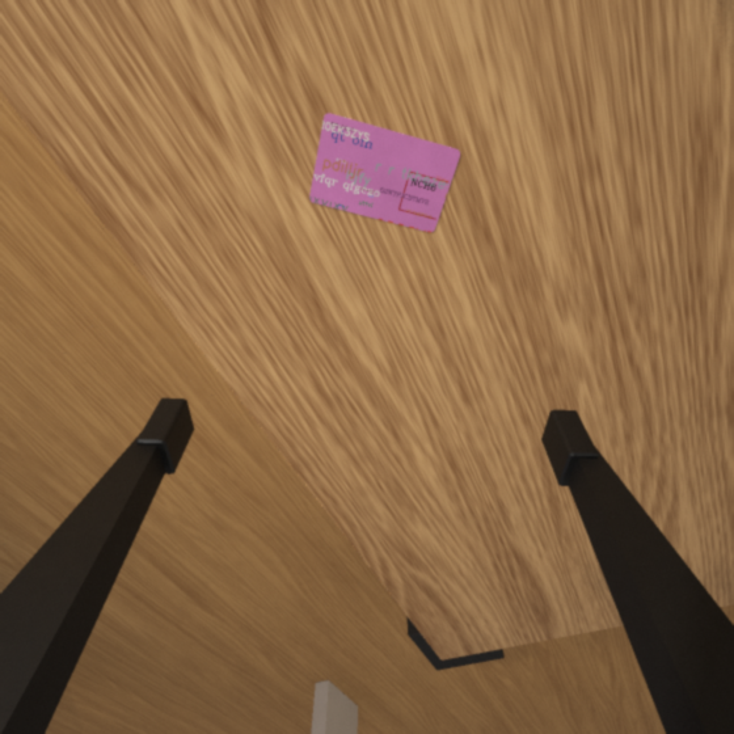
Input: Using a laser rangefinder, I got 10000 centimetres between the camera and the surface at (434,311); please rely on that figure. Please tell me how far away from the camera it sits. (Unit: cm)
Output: Roughly 36.4 centimetres. The 10000 centimetres figure must have the wrong number or unit.
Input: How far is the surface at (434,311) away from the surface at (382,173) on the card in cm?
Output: Roughly 10.7 centimetres
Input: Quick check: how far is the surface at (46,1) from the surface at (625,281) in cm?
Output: Roughly 39.2 centimetres
